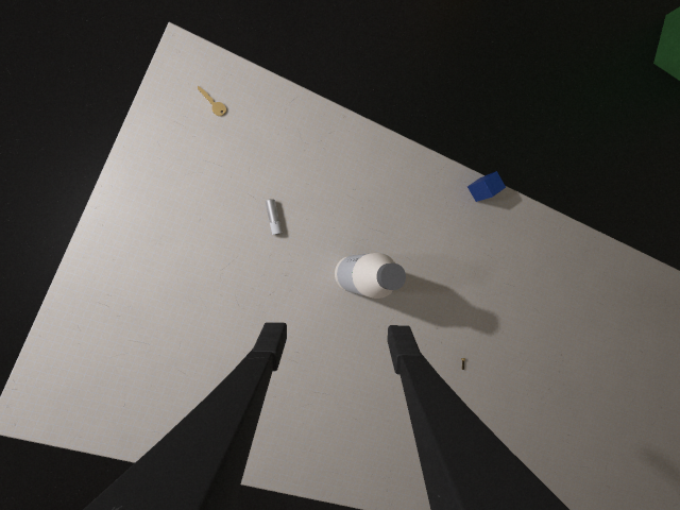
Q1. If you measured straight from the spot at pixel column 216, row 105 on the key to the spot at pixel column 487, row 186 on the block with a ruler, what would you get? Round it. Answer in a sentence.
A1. The straight-line distance between the spot at pixel column 216, row 105 on the key and the spot at pixel column 487, row 186 on the block is 43 cm.

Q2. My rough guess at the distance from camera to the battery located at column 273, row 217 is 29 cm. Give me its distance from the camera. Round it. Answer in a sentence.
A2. The range from the camera to the battery located at column 273, row 217 is 50 cm.

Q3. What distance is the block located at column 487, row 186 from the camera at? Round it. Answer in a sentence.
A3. The range from the camera to the block located at column 487, row 186 is 55 cm.

